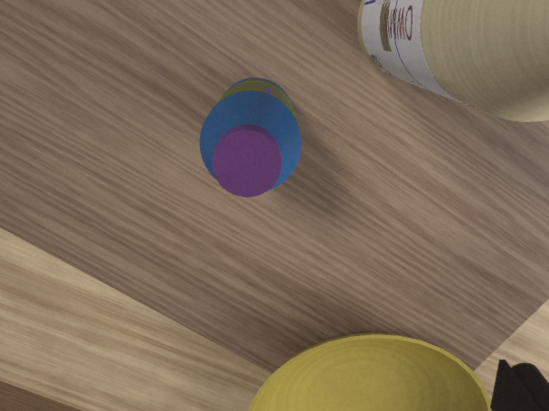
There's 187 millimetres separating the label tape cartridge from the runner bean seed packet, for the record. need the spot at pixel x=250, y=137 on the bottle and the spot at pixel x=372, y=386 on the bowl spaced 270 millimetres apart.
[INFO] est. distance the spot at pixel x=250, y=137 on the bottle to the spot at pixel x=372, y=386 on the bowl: 274 millimetres
